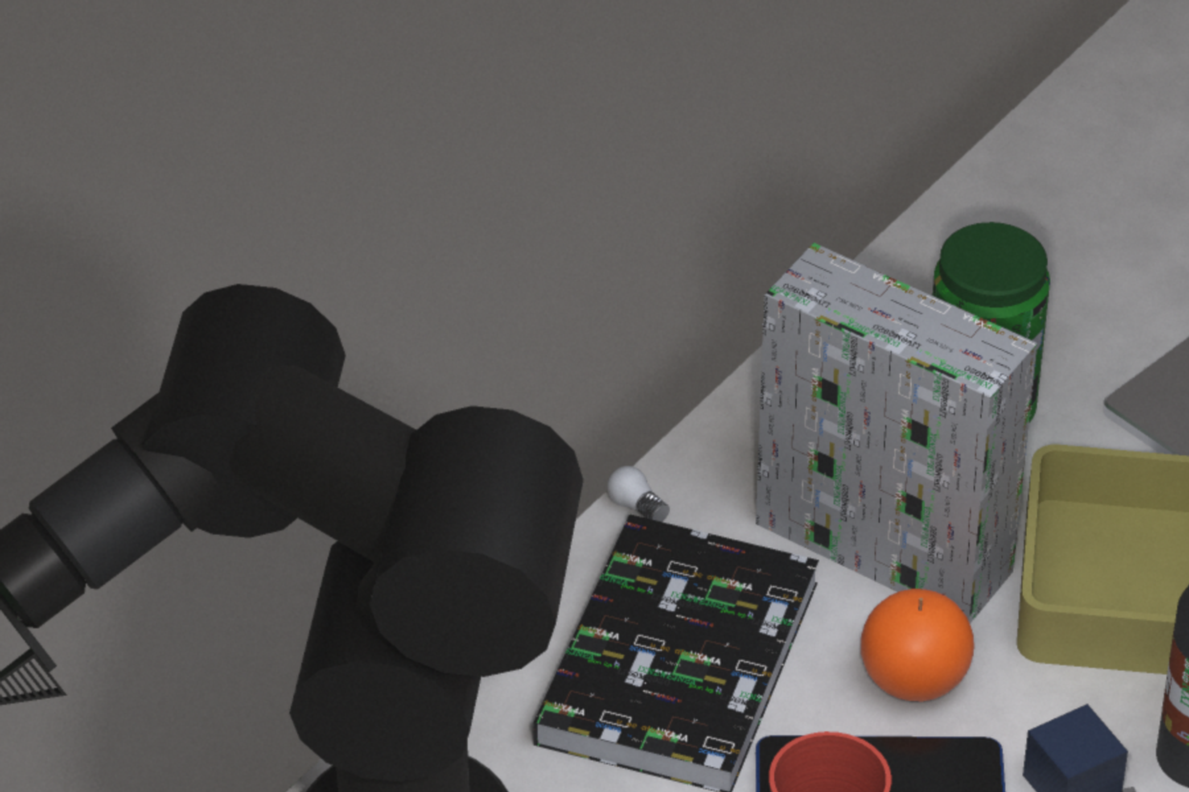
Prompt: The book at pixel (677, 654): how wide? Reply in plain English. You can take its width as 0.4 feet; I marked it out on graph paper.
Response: Width-wise, the book at pixel (677, 654) comes in at 0.4 feet.

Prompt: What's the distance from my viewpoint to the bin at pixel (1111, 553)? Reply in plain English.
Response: Along the camera's viewing axis, the bin at pixel (1111, 553) is 8.1 feet out.

